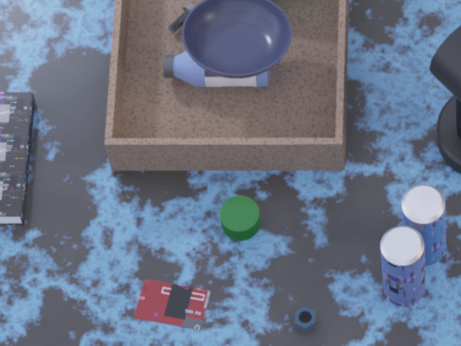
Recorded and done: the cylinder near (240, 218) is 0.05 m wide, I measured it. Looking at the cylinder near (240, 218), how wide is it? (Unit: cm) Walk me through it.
Actual size = 5.0 cm (from the question)
Answer: 5.0 cm
